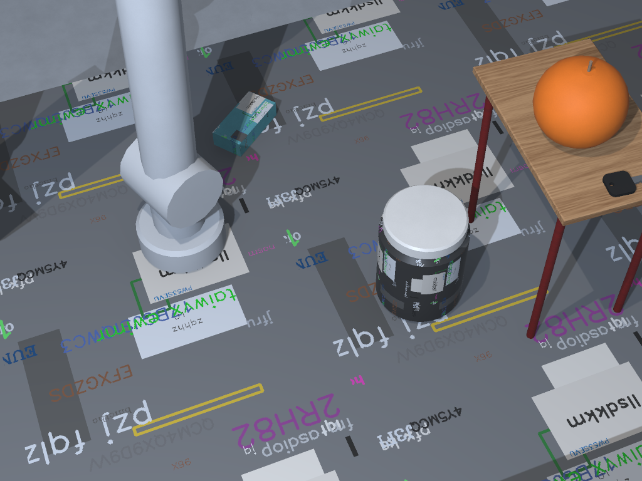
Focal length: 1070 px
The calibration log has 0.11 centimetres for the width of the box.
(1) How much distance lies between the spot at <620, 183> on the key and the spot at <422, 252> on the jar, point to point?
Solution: About 18.2 centimetres.
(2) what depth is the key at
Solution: About 86.8 centimetres.
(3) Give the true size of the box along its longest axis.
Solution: About 7.6 centimetres.
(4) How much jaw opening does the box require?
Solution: It looks closer to 4 centimetres, so I'd double-check that 0.11 centimetres.
